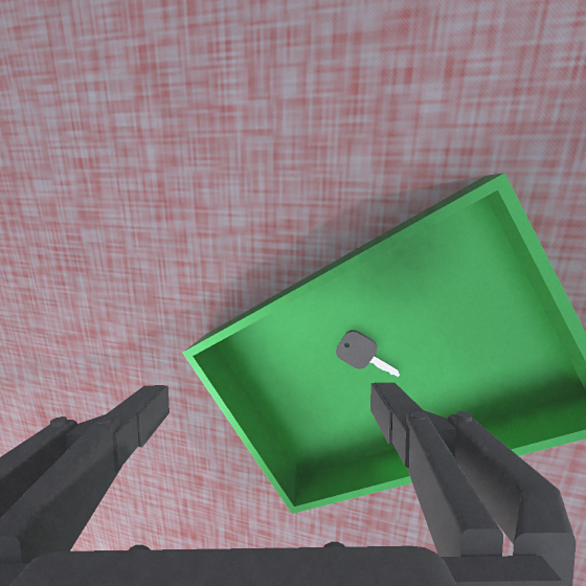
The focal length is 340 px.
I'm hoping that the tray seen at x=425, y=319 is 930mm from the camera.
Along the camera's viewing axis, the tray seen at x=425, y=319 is 226mm out.
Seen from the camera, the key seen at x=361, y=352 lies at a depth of 241mm.
